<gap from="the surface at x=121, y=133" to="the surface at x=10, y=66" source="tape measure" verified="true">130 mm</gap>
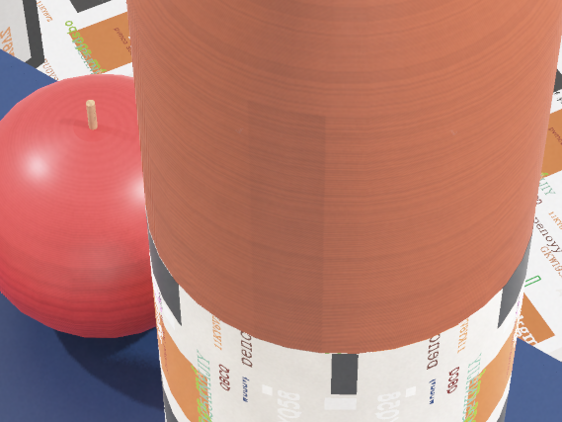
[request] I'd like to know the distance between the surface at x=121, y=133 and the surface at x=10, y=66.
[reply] 130 mm
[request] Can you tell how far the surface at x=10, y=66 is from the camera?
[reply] ~719 mm
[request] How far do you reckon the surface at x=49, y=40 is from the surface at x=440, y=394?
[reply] ~2032 mm
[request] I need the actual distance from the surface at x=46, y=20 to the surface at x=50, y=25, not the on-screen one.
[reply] ~10 mm
